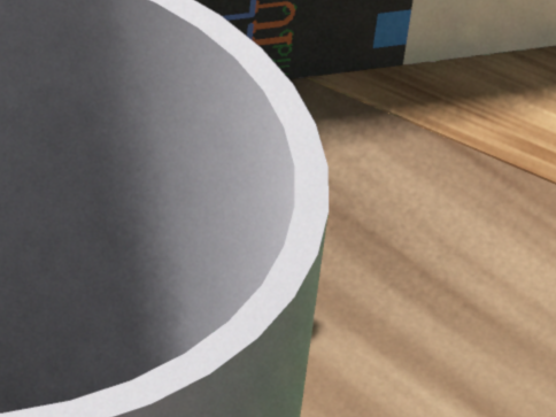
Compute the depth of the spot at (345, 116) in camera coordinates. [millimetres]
364 mm

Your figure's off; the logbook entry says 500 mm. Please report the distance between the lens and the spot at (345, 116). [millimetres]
500 mm

